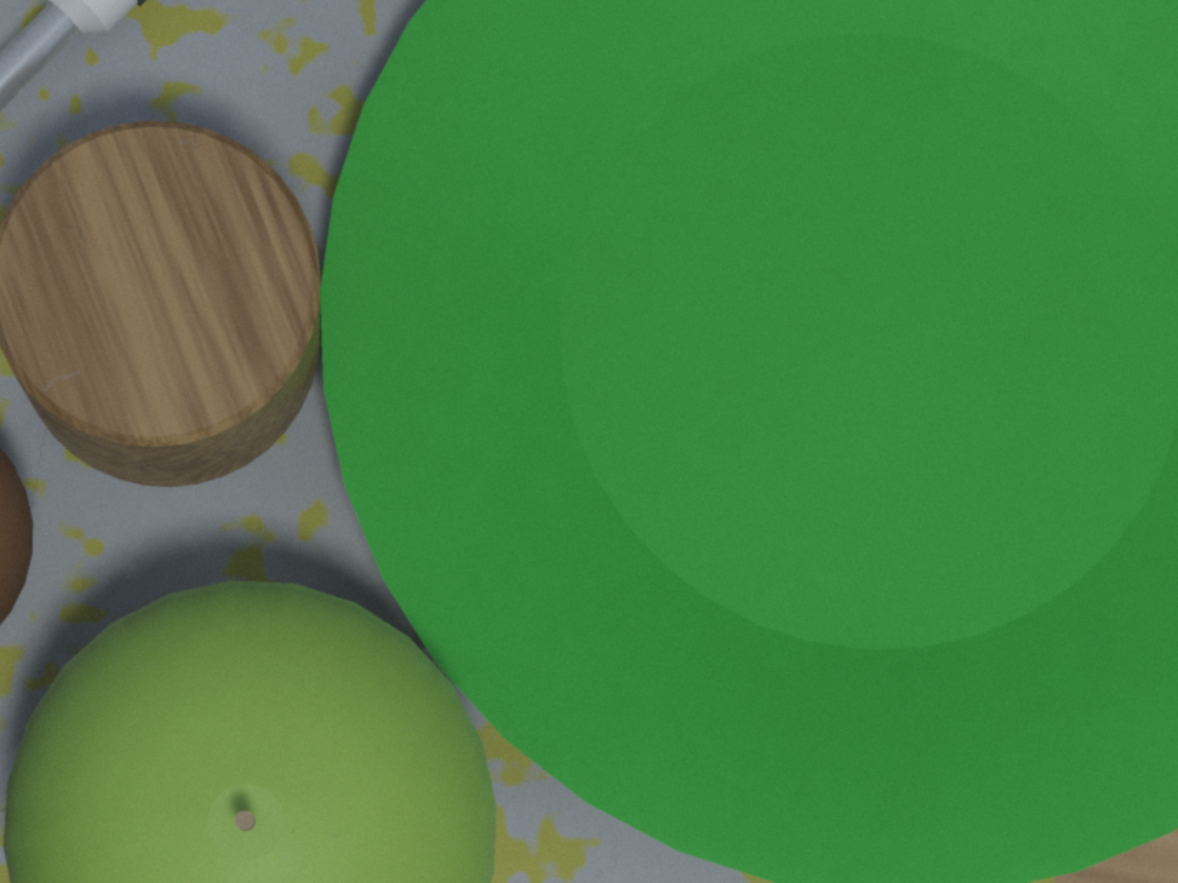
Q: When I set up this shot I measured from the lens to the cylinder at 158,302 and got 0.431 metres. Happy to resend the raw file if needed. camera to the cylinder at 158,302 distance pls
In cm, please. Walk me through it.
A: Depth = 43.1 cm, as given
No estimate is needed, so the answer is 43.1 cm.
